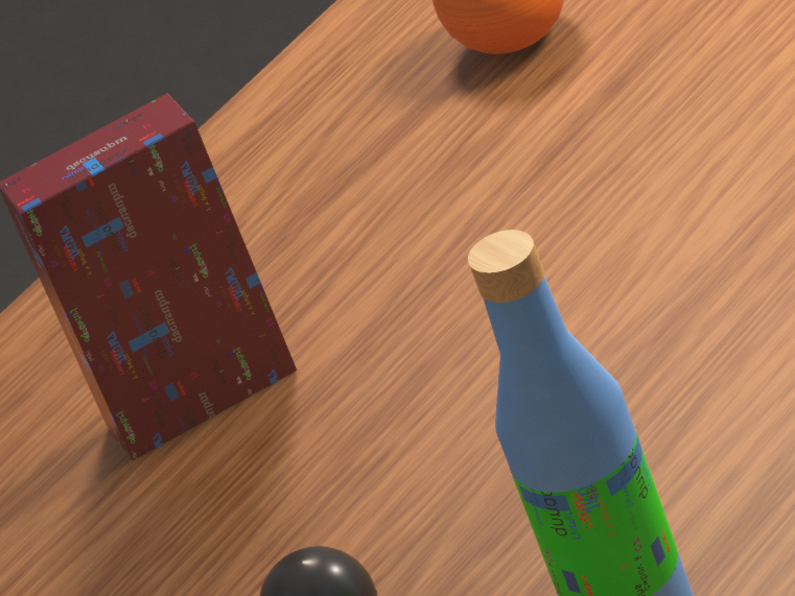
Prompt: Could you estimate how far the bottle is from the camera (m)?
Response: 1.63

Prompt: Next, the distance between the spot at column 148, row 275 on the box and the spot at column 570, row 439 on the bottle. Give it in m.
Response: 0.36

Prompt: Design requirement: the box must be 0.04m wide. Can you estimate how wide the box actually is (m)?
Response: 0.11

